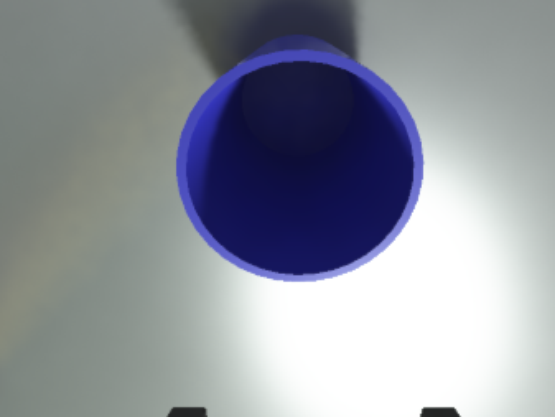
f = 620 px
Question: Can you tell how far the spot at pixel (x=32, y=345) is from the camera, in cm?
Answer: 32.9cm.

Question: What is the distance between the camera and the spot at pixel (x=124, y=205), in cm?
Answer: 29.3cm.

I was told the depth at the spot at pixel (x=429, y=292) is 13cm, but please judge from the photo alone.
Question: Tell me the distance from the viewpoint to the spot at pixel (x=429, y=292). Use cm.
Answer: 31.1cm.

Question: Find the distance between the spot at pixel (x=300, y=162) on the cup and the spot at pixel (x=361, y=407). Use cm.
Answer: 15.8cm.

